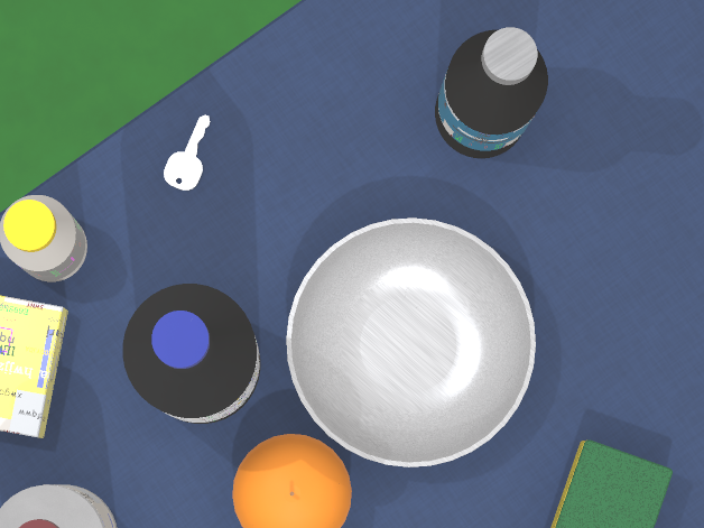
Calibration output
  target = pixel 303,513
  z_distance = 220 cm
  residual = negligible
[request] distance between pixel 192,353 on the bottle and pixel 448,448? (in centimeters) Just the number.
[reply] 44
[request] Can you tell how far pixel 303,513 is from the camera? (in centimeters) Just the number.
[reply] 220
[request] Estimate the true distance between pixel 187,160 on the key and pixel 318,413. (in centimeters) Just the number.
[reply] 26
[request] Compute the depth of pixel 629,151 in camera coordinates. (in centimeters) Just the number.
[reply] 233
